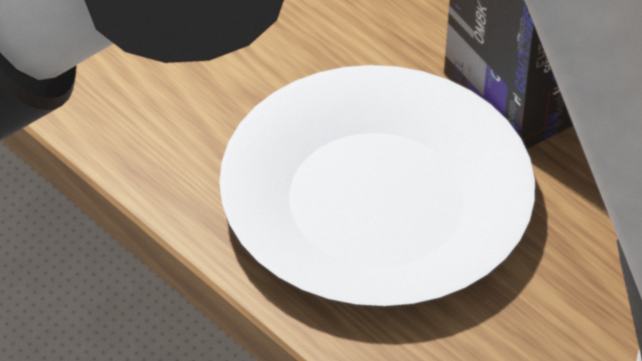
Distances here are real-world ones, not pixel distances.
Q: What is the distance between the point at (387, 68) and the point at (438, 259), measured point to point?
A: 11.4 cm
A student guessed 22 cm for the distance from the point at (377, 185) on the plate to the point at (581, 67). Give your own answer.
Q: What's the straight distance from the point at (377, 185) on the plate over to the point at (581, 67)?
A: 35.1 cm
